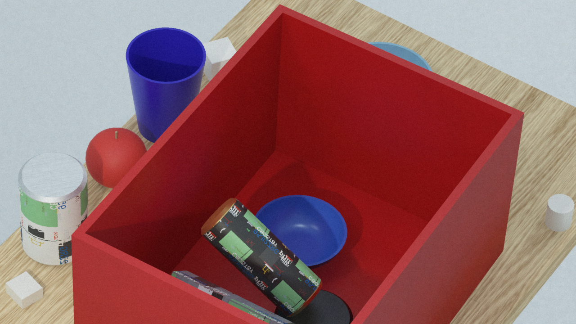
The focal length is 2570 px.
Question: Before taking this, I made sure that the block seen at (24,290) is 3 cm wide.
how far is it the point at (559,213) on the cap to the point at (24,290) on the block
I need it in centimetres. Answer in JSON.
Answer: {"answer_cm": 56}

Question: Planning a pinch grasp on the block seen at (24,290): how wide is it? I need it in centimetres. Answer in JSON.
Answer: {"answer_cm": 3}

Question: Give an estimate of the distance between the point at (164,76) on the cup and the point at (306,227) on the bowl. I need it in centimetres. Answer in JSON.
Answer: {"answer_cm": 24}

